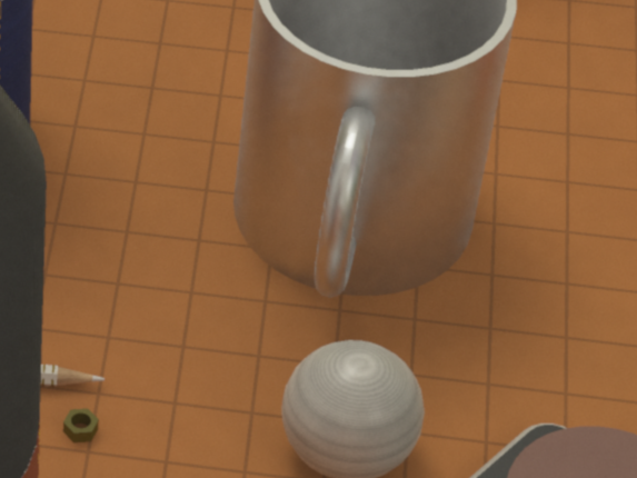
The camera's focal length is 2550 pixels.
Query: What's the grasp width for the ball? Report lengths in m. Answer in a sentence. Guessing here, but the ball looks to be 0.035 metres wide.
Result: The width of the ball is 0.042 metres.
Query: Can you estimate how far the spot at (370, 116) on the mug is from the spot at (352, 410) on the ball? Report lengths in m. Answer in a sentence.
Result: The spot at (352, 410) on the ball and the spot at (370, 116) on the mug are 0.092 metres apart.
